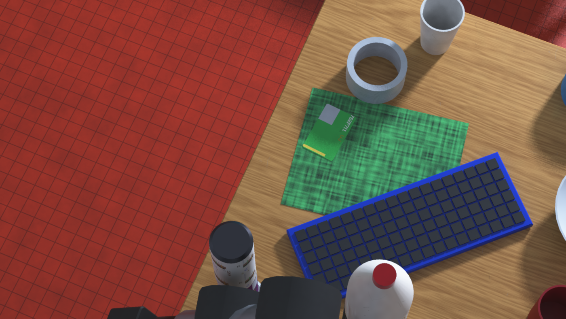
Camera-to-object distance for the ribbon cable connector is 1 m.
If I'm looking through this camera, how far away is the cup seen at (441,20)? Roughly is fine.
~2 m
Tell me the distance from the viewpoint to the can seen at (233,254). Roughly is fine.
~1.4 m
